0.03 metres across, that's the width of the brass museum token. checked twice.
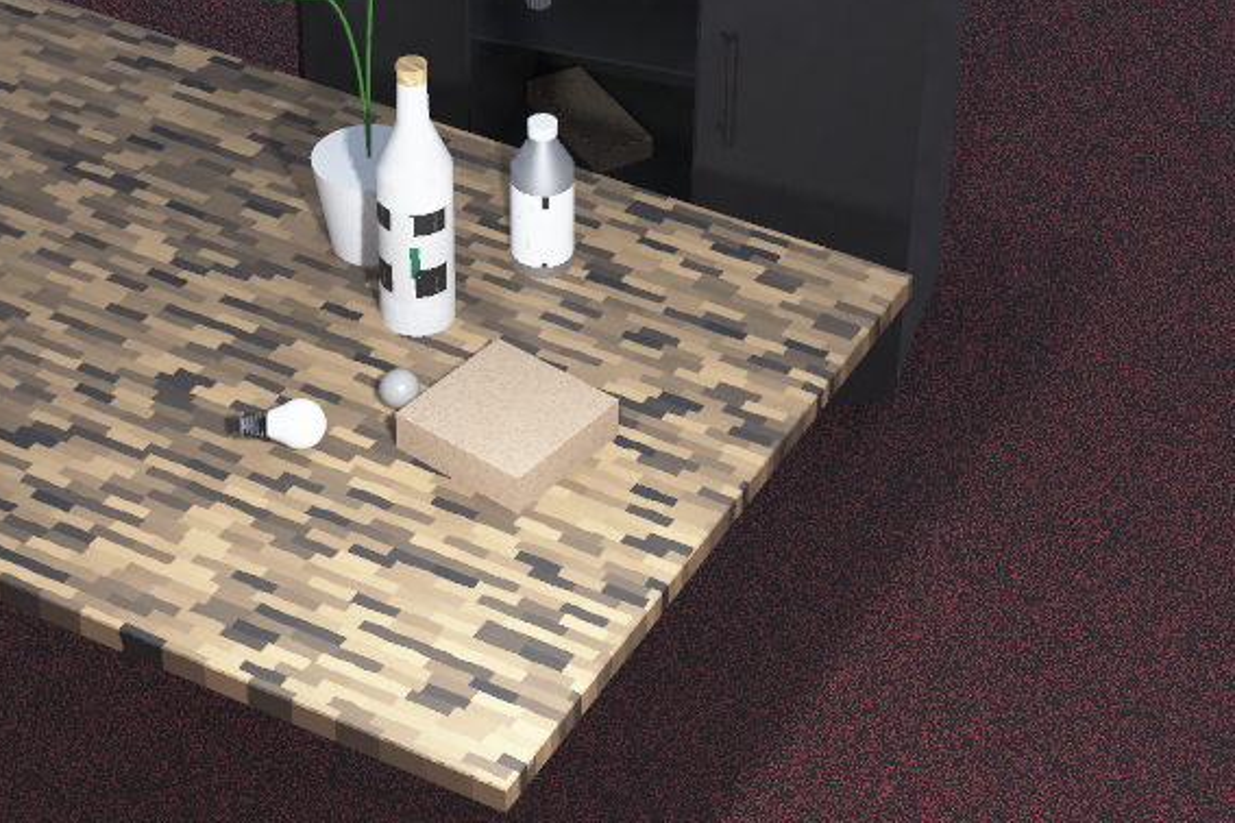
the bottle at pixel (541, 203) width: 0.06 metres.
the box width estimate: 0.16 metres.
